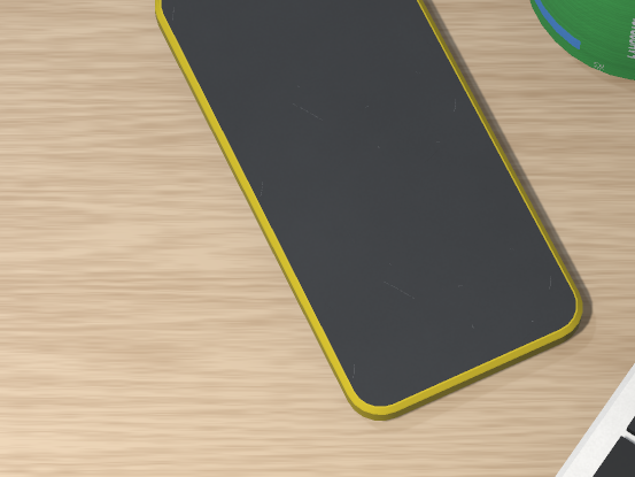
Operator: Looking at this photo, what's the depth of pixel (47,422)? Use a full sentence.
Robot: The range from the camera to pixel (47,422) is 41.8 inches.
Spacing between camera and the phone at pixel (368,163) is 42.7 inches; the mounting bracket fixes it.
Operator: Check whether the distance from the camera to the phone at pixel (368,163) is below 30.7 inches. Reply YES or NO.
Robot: NO
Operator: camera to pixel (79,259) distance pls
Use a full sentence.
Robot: The scene depth at pixel (79,259) is 42.6 inches.
